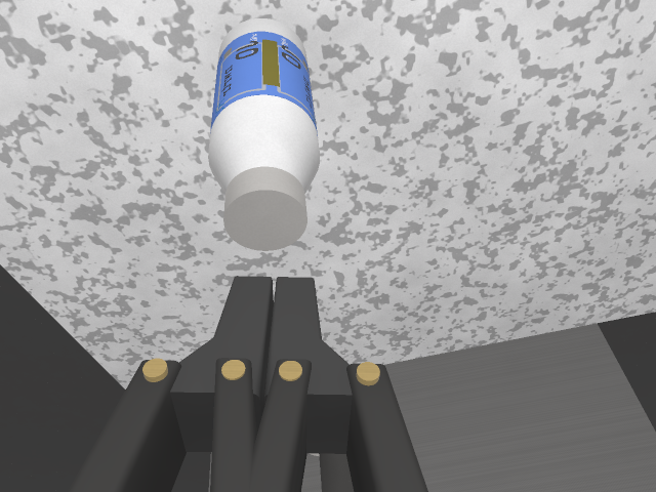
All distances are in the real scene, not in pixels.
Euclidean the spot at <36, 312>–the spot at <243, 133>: 1.537 m
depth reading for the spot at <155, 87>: 0.283 m
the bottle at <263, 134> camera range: 0.199 m
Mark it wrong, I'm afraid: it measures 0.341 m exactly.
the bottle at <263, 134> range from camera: 0.341 m
